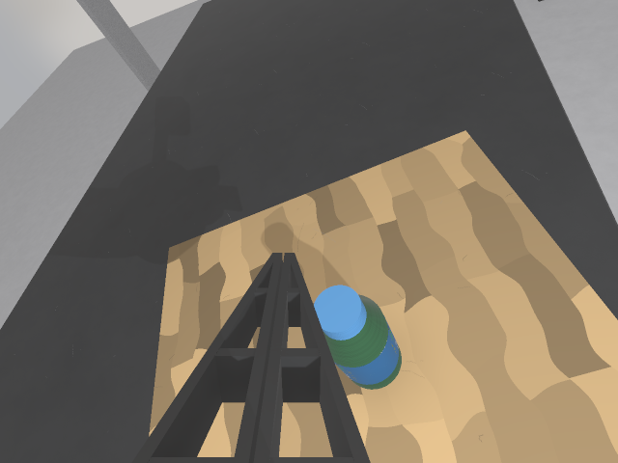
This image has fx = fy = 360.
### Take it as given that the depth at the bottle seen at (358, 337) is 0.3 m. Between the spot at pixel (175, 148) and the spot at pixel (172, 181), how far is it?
0.12 m

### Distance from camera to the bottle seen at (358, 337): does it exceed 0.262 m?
yes

